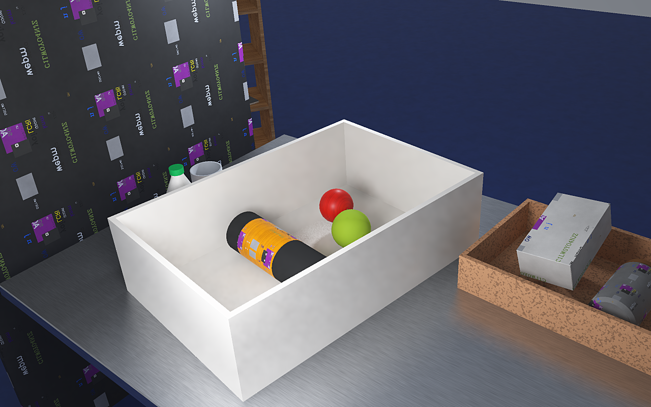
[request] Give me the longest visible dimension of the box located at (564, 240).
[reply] 18 cm
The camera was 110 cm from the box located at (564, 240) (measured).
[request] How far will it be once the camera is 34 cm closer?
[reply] 76 cm
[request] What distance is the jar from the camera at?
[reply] 102.8 cm
